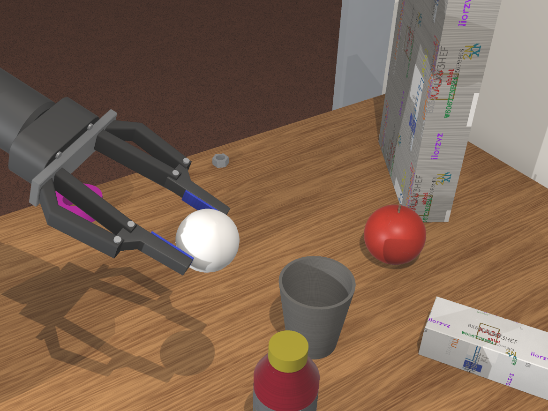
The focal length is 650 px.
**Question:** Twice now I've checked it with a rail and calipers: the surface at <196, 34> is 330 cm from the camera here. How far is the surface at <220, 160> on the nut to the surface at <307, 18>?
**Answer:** approximately 280.8 cm

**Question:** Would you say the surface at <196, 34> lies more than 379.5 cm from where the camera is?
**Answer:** no

